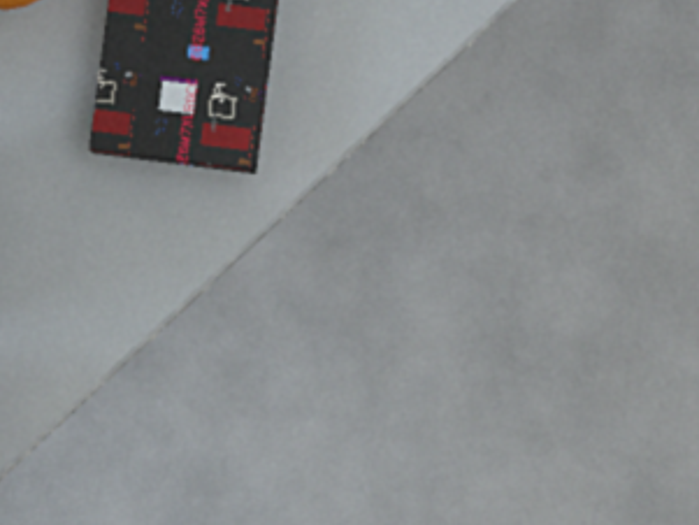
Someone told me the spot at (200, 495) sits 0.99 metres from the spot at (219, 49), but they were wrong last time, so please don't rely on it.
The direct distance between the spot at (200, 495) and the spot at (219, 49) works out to 0.79 metres.
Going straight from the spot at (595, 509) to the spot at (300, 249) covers 0.25 metres.
